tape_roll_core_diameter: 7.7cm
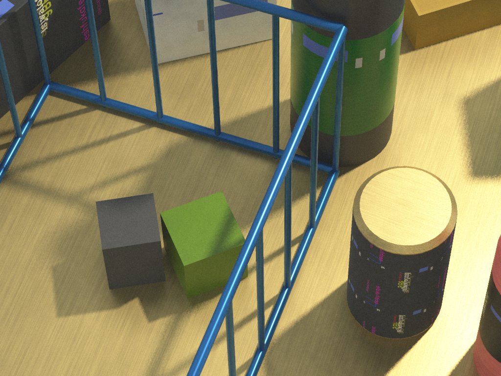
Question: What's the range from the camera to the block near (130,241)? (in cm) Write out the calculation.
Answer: Real size ≈ 3.9 cm
Edge pixels: (102, 245), (159, 237)
Size in pixels = √((159 − 102)² + (245 − 237)²) = 58 px
Focal length ≈ 1600 px
Depth = focal length × real size ÷ size in pixels = 1600 × 3.9 ÷ 58 = 107.6 cm
